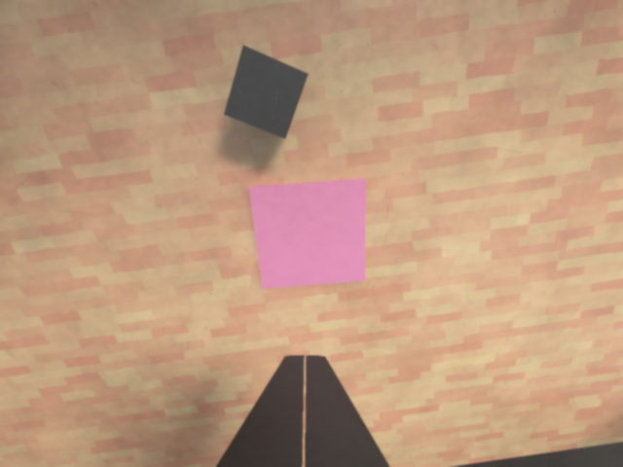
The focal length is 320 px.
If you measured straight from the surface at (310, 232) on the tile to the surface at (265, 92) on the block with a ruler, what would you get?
12 centimetres
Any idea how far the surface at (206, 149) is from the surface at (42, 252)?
17.4 centimetres
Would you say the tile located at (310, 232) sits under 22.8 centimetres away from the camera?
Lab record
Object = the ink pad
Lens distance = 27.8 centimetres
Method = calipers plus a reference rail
no
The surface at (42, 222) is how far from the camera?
26.6 centimetres
